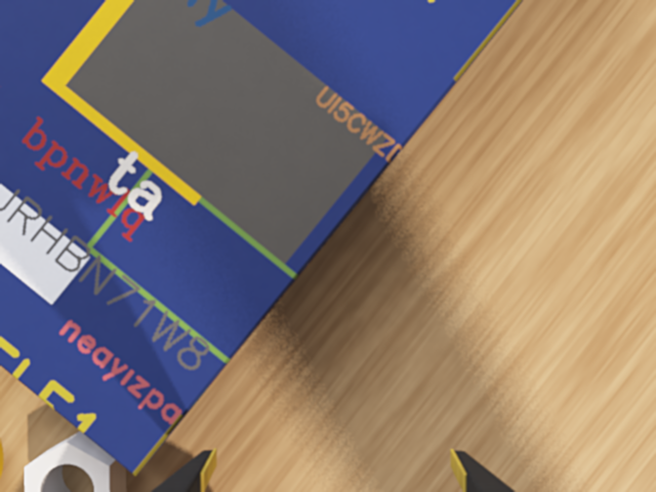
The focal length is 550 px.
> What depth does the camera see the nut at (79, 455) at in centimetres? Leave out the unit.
16.5
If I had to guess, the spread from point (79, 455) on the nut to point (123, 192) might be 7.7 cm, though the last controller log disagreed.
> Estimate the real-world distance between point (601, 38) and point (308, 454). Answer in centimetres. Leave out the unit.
16.6
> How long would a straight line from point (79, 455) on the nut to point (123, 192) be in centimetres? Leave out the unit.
8.1
